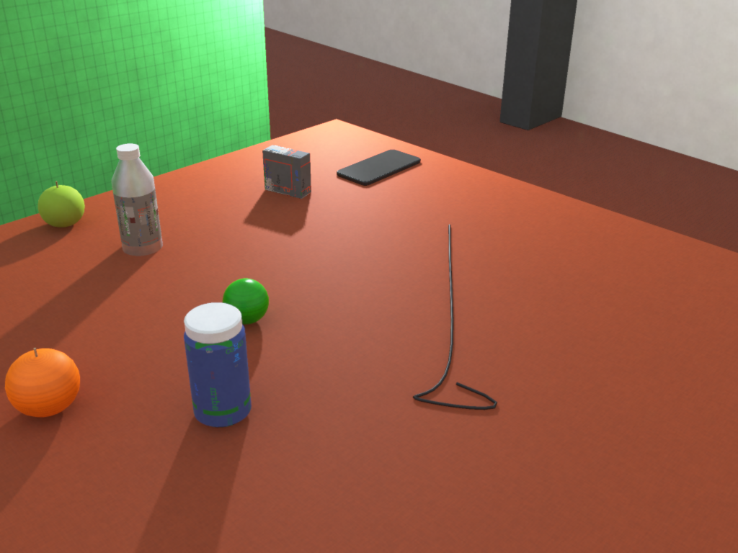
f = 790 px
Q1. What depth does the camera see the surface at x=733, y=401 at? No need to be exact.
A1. About 86 centimeters.

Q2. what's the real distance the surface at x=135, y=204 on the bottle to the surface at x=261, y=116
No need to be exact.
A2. About 79 centimeters.

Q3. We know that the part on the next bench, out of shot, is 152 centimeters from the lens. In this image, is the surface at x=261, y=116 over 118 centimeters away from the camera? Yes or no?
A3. Yes.

